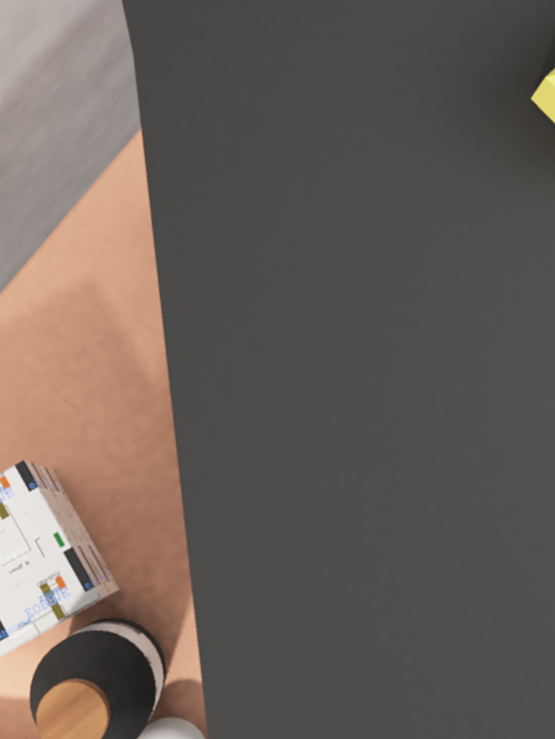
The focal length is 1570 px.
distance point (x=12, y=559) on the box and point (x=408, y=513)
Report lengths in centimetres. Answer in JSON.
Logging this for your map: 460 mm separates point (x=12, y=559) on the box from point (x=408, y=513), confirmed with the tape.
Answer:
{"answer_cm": 46}
